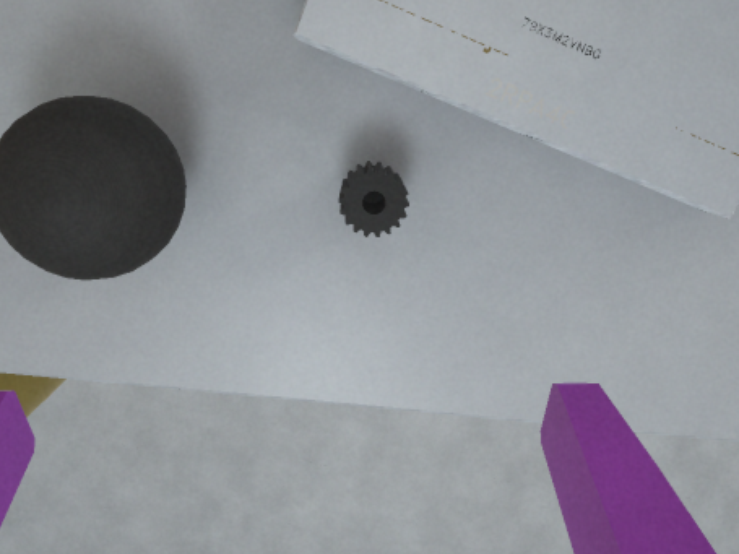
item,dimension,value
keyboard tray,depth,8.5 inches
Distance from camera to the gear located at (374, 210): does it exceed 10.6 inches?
no

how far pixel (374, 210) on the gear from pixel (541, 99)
2.6 inches

